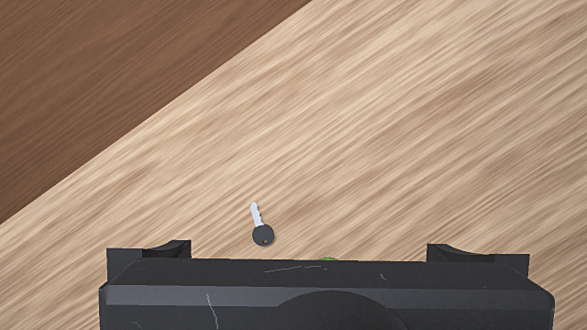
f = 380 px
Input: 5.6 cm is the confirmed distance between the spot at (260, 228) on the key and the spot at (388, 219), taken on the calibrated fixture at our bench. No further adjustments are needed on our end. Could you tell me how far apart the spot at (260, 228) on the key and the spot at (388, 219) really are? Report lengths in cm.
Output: I'll go with the given 5.6 cm.
